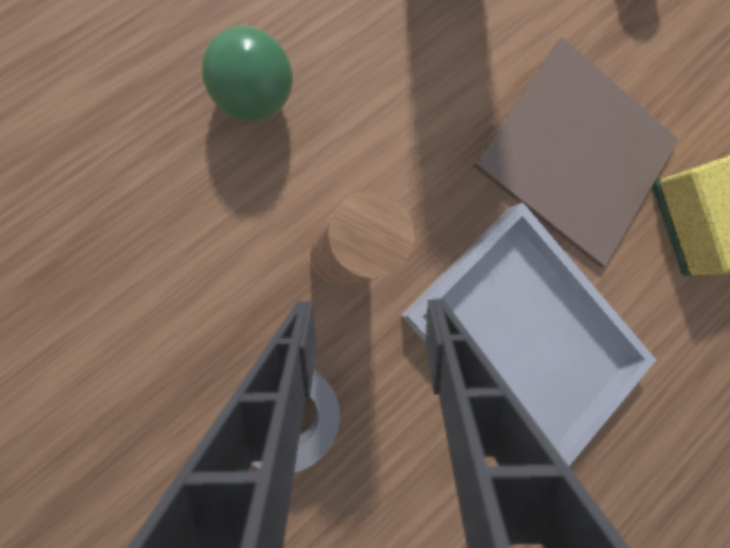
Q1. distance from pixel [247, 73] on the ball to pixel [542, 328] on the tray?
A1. ~22.1 cm

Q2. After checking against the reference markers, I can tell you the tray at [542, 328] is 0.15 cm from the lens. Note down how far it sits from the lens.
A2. I think there's been a mix-up: it looks like 28.3 cm, not 0.15 cm.

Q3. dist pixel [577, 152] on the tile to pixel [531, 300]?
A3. ~10.2 cm

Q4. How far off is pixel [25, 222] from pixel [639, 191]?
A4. ~36.3 cm

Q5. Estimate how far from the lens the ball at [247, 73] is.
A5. ~21.5 cm

